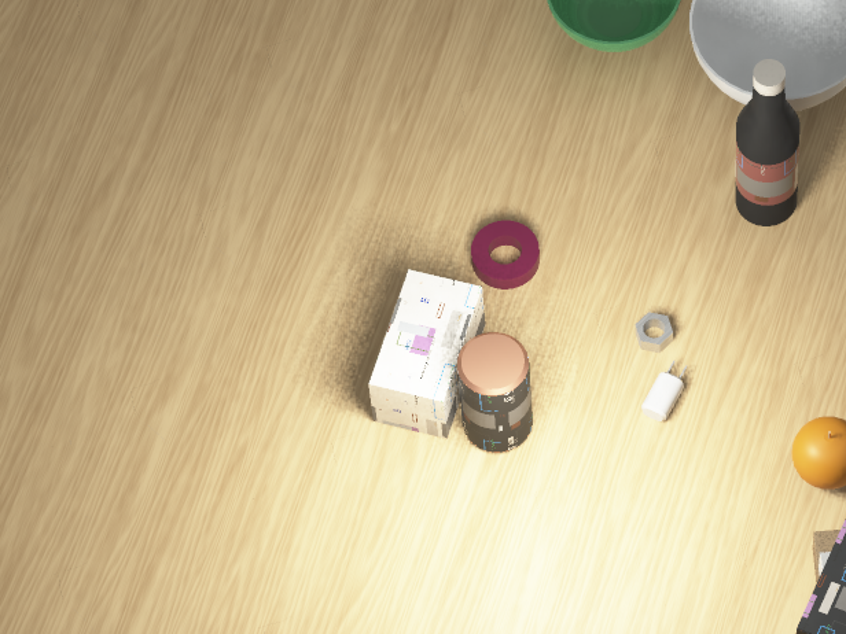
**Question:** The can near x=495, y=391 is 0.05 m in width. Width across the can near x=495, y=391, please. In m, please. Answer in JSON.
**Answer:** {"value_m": 0.05}

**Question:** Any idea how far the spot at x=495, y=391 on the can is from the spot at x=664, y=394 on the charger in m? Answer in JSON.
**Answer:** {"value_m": 0.15}

